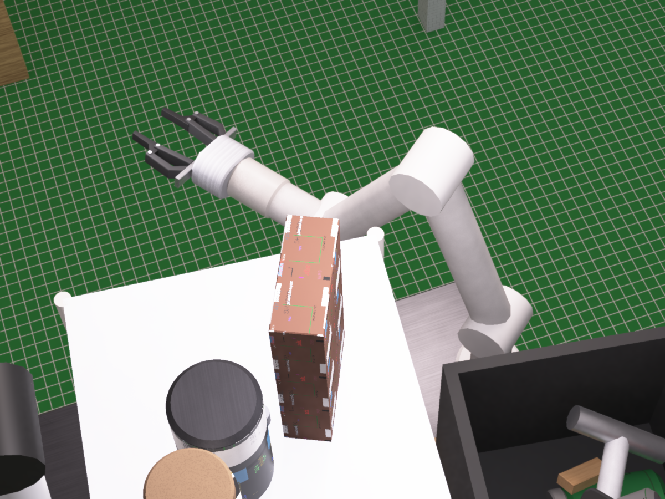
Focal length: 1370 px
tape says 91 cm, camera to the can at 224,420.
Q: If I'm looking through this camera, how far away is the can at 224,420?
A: 91 cm
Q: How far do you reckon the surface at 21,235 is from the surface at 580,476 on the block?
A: 168.9 cm
